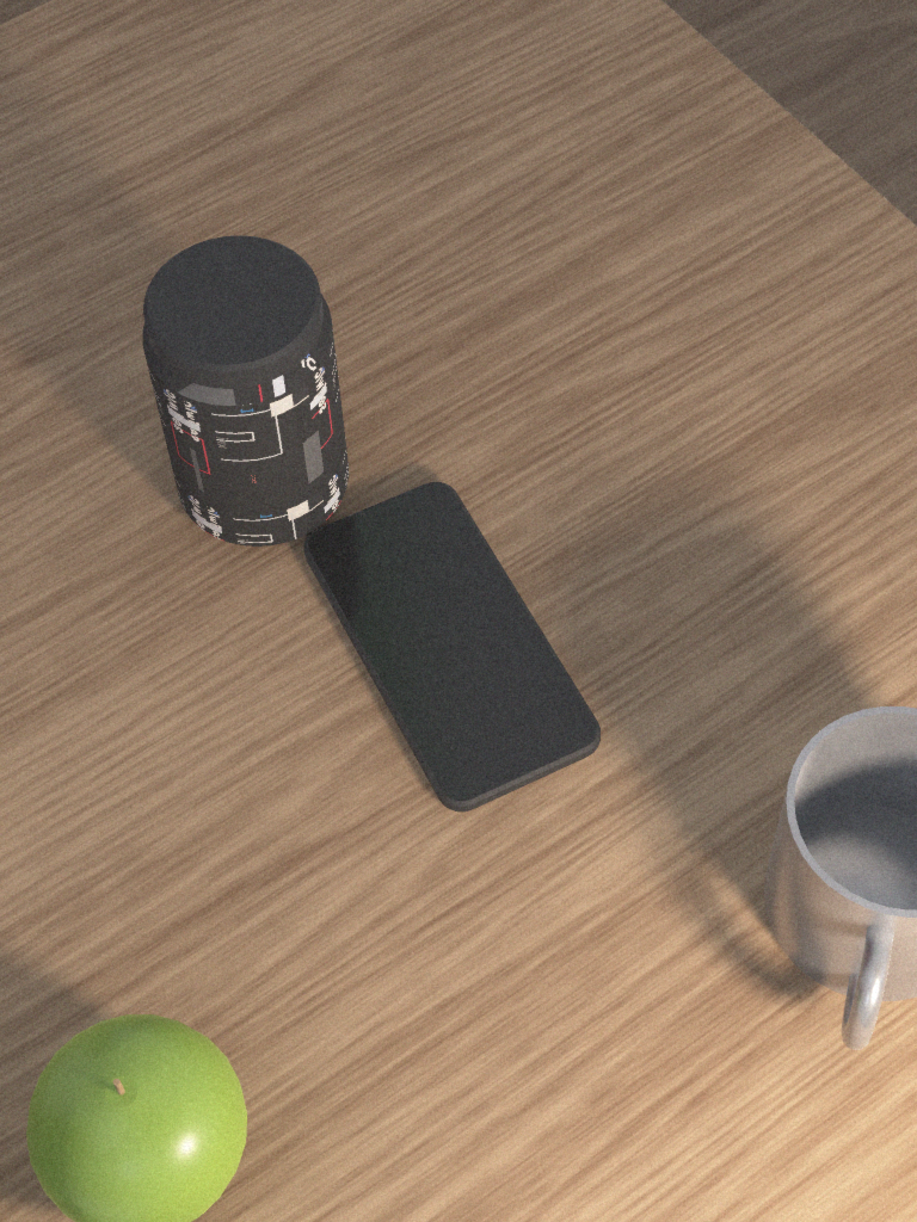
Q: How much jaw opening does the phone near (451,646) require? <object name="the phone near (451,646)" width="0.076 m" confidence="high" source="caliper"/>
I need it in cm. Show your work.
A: Actual size = 7.6 cm, as given
No estimate is needed, so the answer is 7.6 cm.
